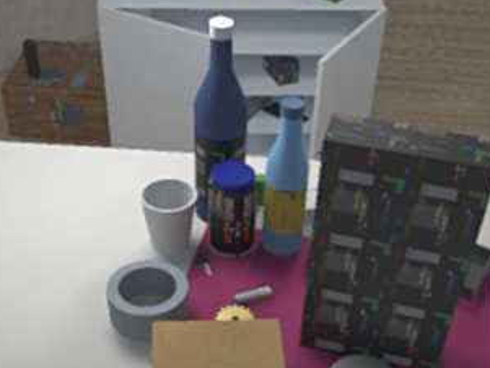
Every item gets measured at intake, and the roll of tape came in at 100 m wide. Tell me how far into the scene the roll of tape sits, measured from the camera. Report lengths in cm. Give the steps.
100 m can't be right, so I'll go by the picture.
True size ≈ 10.0 cm
Endpoints: (108, 301), (188, 301)
Size in the image = 188 − 108 = 80 px
Focal length ≈ 760 px
Distance from the camera = focal length × true size ÷ size in the image = 760 × 10.0 ÷ 80 = 95.0 cm
